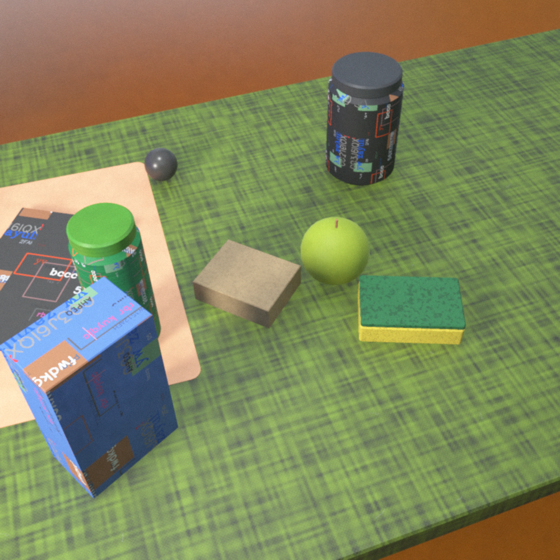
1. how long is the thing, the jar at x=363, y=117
5.9 inches.
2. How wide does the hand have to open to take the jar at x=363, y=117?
Roughly 3.2 inches.
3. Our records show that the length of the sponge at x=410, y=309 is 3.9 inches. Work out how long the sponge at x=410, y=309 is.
Based on your figure, 3.9 inches.
